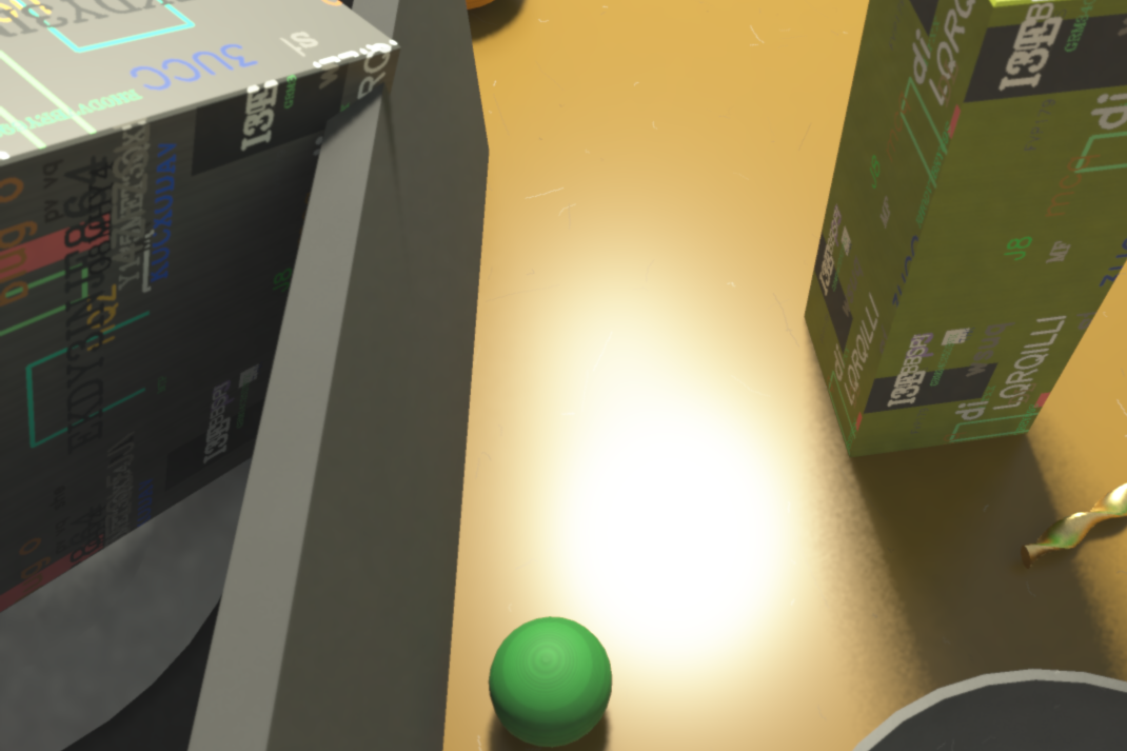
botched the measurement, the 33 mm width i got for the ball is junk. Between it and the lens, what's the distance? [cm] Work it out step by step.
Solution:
Real span ~ 3.8 cm
Endpoints: (489, 681), (612, 681)
Span in the image = 612 - 489 = 123 px
Focal length ~ 1020 px
Distance from the camera = focal length * real span / span in the image = 1020 * 3.8 / 123 = 31.5 cm
